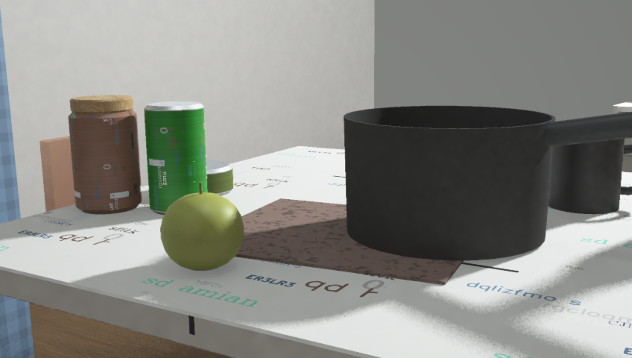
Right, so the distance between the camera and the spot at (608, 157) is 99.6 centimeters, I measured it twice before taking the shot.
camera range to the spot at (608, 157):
99.6 centimeters
